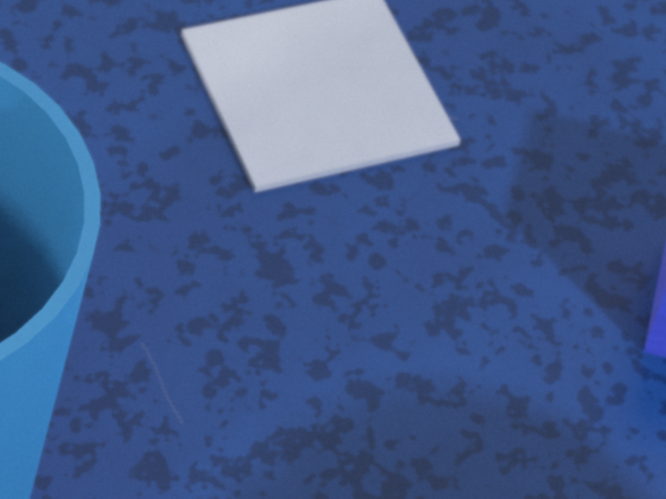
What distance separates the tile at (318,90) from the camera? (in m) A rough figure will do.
approx. 0.6 m
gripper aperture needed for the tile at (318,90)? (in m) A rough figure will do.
approx. 0.06 m
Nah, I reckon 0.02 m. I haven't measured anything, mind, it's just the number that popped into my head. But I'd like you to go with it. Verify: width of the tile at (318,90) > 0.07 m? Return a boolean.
false
